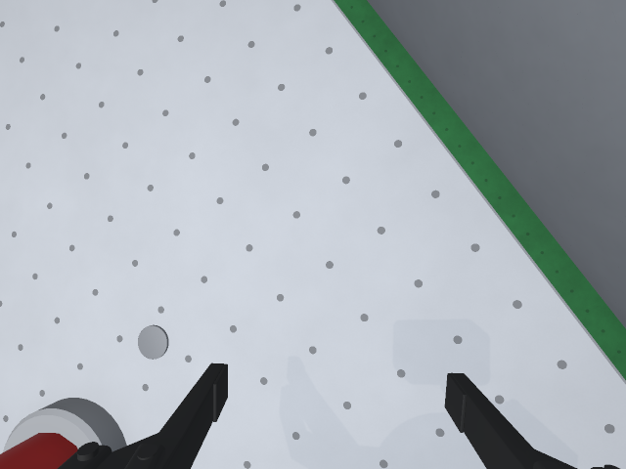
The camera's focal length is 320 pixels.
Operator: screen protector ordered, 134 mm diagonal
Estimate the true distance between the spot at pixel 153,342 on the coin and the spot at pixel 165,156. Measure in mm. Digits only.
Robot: 134
